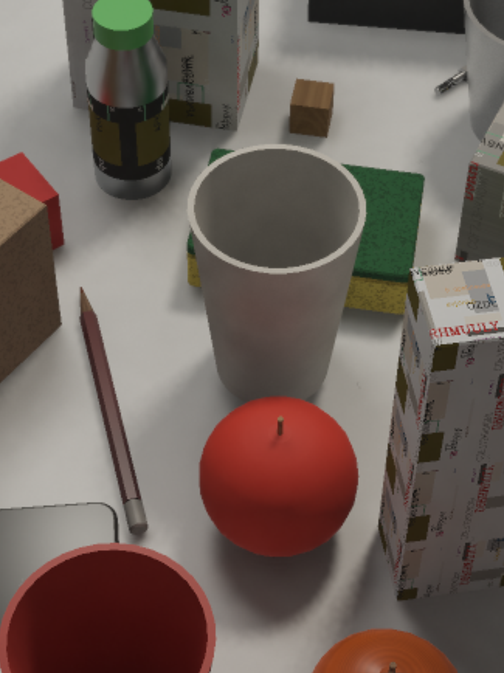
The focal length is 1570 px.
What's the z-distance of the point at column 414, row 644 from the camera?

Approximately 62.1 centimeters.

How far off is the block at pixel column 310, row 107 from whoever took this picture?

Approximately 86.4 centimeters.

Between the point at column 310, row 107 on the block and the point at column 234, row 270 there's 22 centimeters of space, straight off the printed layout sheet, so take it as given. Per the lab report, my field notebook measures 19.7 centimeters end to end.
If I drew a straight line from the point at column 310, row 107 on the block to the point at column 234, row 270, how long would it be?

22 centimeters.

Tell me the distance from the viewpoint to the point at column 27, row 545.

Approximately 70.8 centimeters.

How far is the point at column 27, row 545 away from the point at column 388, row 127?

Approximately 33.2 centimeters.

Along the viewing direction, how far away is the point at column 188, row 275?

Approximately 80.9 centimeters.

